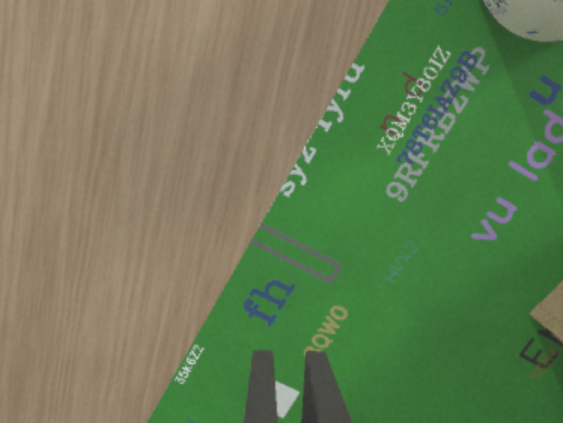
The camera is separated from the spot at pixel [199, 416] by 285 millimeters.
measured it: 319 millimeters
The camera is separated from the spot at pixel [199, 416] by 319 millimeters.
